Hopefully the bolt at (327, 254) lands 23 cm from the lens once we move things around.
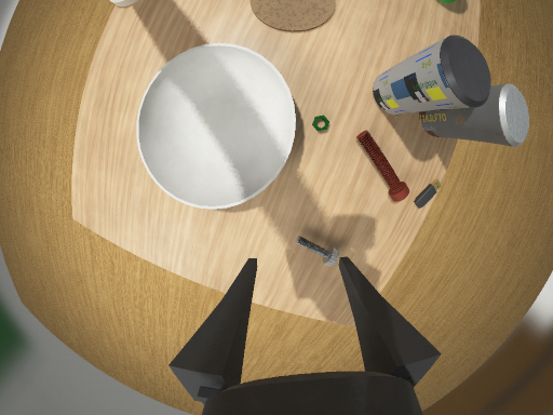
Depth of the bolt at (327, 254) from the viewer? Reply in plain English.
Close to 26.1 cm.
